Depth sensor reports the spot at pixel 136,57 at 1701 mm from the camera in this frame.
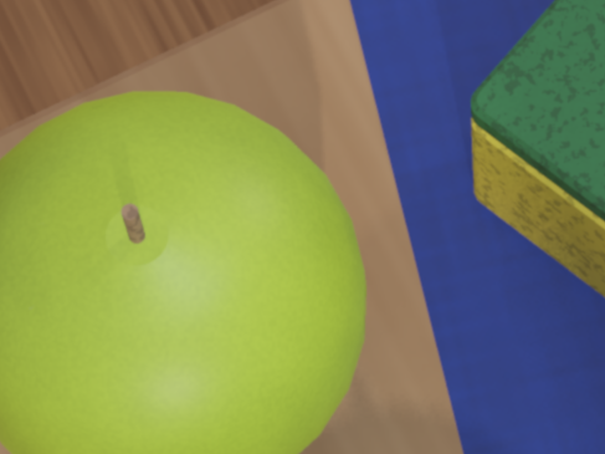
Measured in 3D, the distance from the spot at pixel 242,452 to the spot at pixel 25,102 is 1115 mm.
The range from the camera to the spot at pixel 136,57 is 1701 mm.
